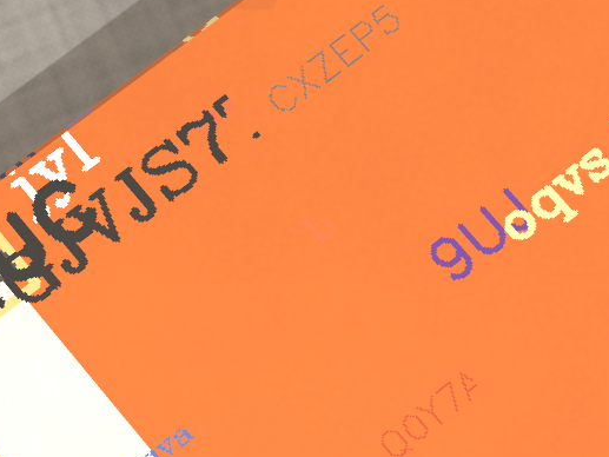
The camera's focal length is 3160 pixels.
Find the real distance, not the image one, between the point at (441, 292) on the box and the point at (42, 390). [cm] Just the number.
4.7
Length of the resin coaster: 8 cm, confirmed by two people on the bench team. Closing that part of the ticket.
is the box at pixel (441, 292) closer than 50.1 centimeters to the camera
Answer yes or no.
yes
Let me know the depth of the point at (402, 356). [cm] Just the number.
36.3
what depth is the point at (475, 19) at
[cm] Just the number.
37.7
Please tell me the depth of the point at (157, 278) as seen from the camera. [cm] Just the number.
36.6
